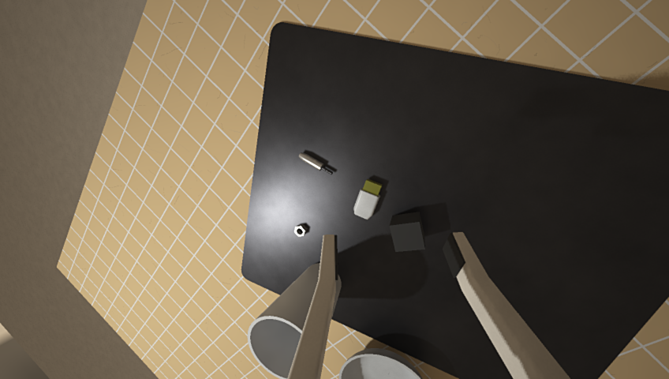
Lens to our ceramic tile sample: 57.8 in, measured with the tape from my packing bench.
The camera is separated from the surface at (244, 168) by 12.5 in.
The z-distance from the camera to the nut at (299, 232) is 12.2 in.
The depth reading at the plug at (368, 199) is 10.3 in.
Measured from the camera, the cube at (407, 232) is 9.5 in away.
